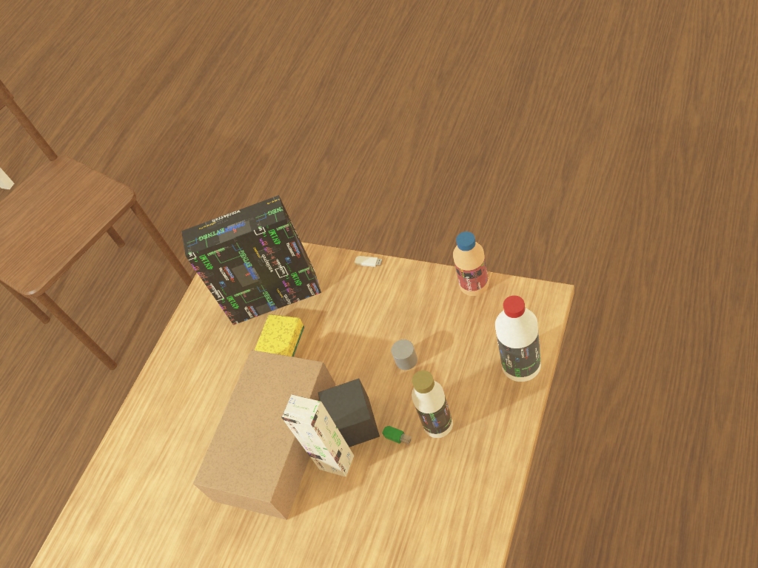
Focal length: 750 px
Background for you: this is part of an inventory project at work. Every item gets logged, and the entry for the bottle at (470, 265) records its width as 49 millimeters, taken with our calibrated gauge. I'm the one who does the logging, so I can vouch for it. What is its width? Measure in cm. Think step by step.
Actual size ≈ 4.9 cm (your figure)
So the width is 4.9 cm.
